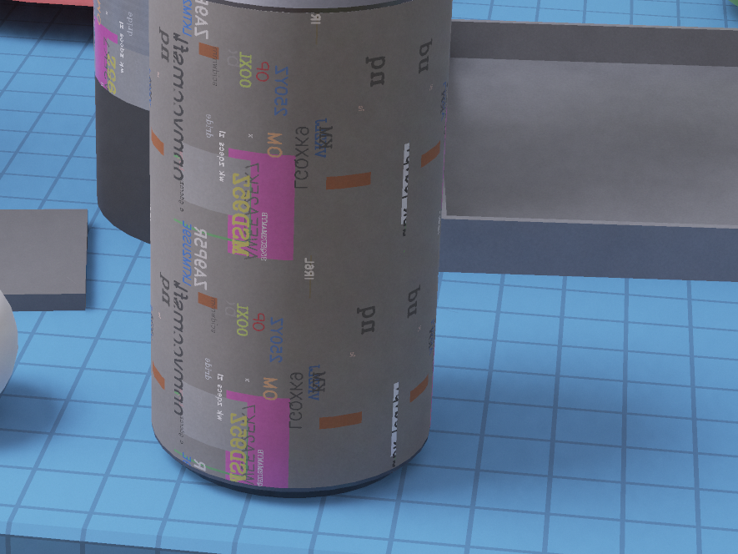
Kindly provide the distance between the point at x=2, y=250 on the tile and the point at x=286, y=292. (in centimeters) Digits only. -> 15.4
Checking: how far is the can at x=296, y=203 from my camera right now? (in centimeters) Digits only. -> 49.2
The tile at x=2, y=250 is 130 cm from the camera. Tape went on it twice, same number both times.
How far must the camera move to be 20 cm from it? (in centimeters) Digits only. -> 110
